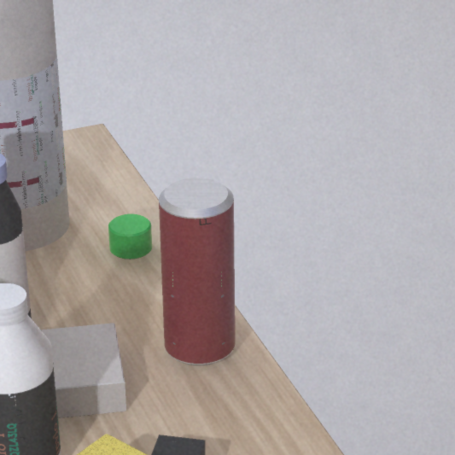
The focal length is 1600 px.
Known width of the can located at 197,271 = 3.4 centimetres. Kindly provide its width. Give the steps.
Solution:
Actual size = 3.4 cm (from the question)
No estimate is needed, so the answer is 3.4 cm.
